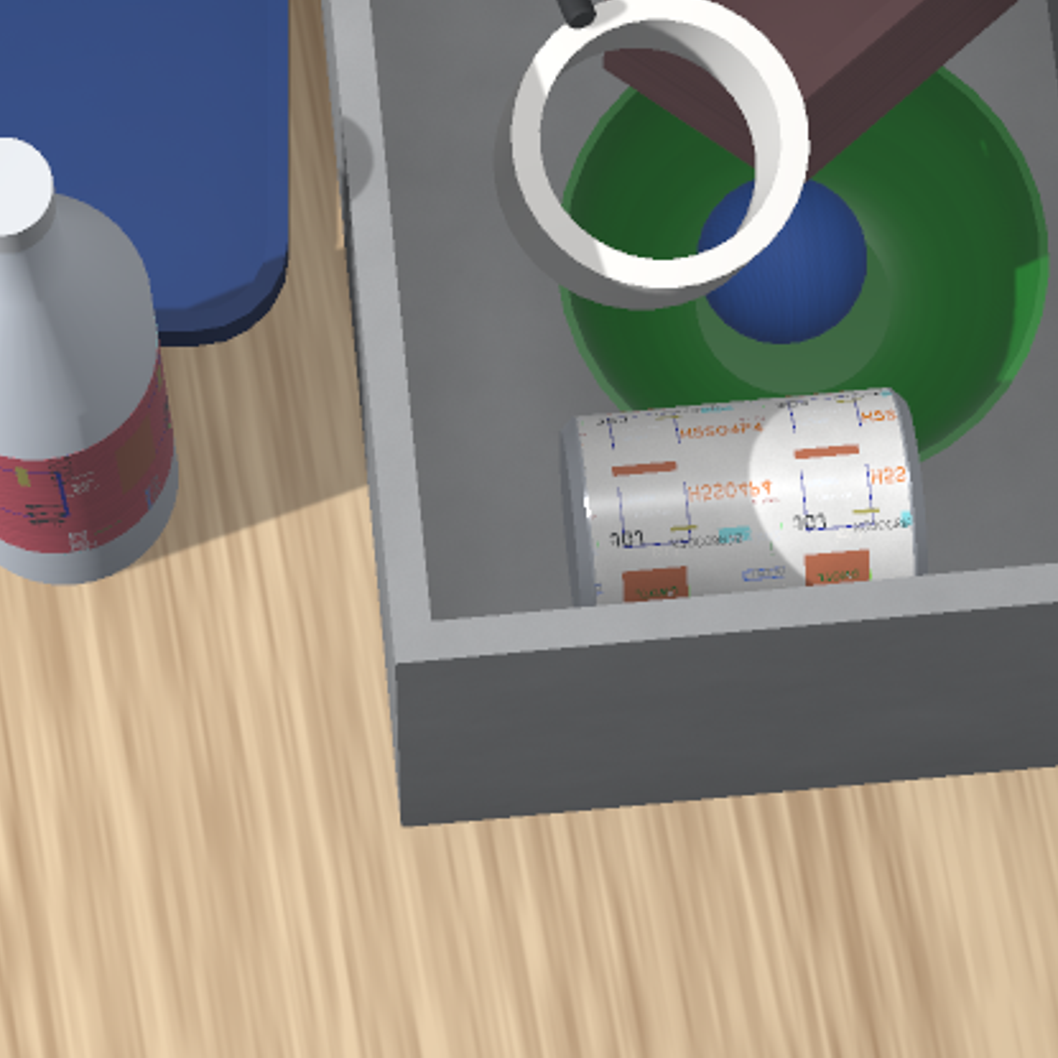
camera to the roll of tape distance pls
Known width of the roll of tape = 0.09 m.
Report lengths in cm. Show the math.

Real size = 9.0 cm (from the question)
Edge pixels: (536, 263), (763, 36)
Apparent size = √((763 - 536)² + (263 - 36)²) = 321 px
Focal length ≈ 5840 px
Depth = focal length · real size / apparent size = 5840 · 9.0 / 321 = 163.7 cm
